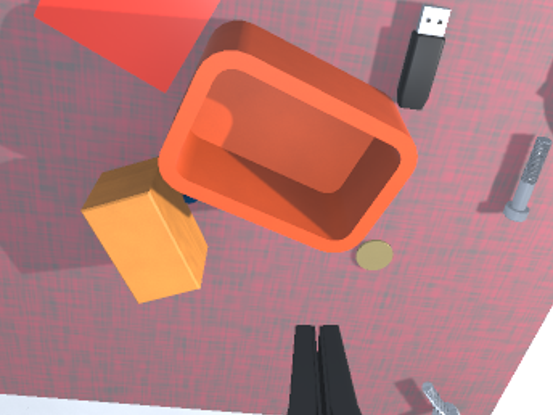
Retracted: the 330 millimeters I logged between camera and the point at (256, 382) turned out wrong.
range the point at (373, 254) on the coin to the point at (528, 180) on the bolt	93 millimeters
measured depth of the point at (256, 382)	373 millimeters
